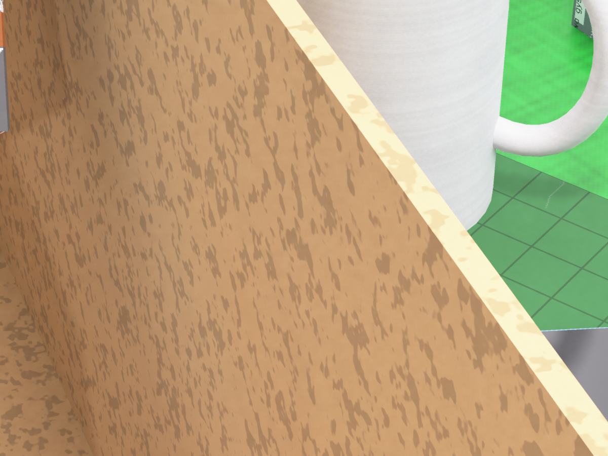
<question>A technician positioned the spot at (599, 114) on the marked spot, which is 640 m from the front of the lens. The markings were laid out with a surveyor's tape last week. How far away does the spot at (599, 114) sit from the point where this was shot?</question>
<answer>It looks closer to 638 mm, so I'd double-check that 640 m.</answer>
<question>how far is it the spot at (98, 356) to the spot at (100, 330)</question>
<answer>approx 12 mm</answer>
